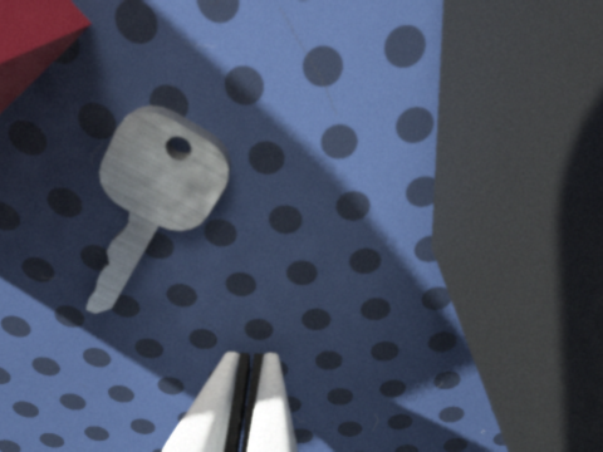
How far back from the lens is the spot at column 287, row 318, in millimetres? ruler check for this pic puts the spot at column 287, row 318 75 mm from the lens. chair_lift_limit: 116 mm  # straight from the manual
75 mm.
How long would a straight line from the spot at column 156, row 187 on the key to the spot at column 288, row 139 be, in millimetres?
About 18 mm.
